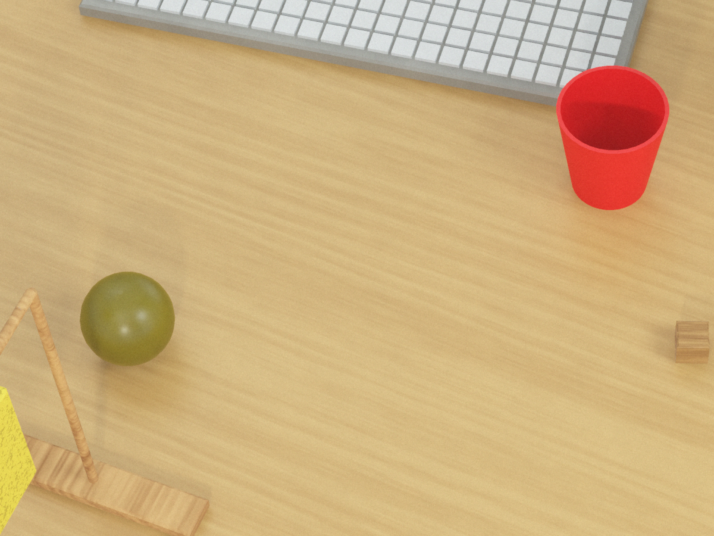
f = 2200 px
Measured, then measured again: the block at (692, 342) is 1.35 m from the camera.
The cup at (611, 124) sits 1.44 m from the camera.
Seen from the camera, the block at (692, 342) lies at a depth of 1.35 m.
